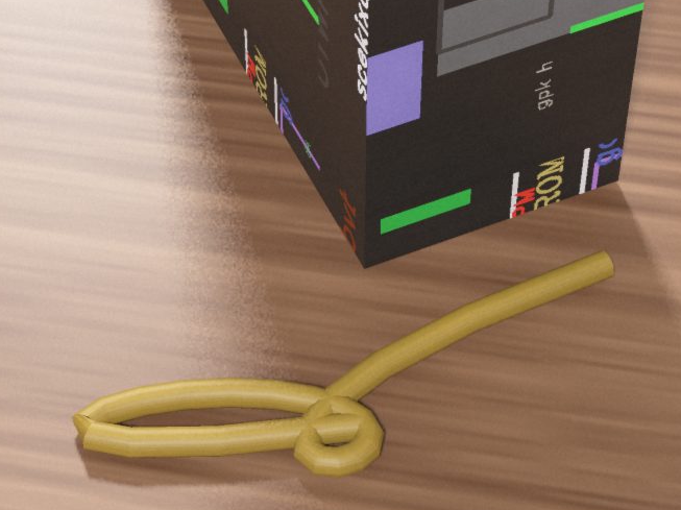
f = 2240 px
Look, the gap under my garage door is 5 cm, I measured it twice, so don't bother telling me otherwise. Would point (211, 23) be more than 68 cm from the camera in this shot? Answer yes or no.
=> No
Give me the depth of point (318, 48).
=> Depth: 47 cm.
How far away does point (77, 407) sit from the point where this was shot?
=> 47 cm, roughly.
